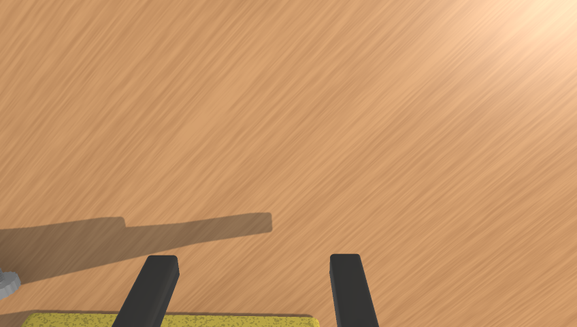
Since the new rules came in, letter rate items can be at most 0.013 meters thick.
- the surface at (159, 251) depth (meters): 0.147
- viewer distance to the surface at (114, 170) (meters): 0.135
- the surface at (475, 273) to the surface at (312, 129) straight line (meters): 0.086
